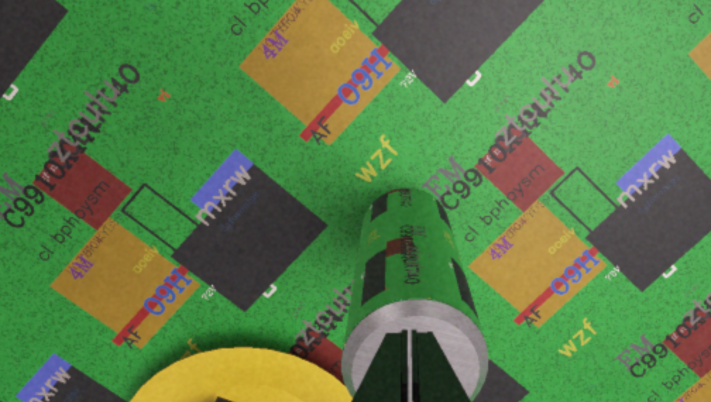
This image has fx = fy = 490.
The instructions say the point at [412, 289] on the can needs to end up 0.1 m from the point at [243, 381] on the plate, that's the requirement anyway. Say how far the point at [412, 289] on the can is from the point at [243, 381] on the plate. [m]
0.2 m
